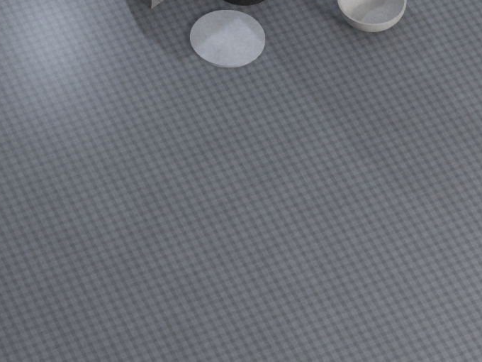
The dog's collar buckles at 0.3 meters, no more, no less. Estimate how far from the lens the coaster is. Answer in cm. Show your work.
True size ≈ 9.9 cm
Edges: (190, 38), (264, 38)
Size in pixels = 264 - 190 = 74 px
Focal length ≈ 2660 px
Depth = focal length × true size / size in pixels = 2660 × 9.9 / 74 = 355.9 cm
